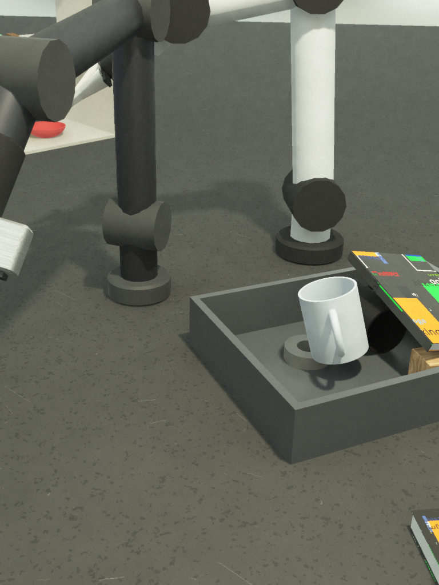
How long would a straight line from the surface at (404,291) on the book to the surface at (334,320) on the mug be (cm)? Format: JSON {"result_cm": 16.2}
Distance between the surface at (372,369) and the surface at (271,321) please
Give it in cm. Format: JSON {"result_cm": 17.5}
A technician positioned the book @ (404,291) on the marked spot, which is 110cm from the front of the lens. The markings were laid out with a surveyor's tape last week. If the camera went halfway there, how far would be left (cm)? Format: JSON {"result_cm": 55}
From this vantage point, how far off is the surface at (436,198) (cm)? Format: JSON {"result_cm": 182.7}
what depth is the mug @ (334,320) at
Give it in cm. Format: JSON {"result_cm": 98.5}
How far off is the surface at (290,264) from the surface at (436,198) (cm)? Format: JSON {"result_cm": 58.3}
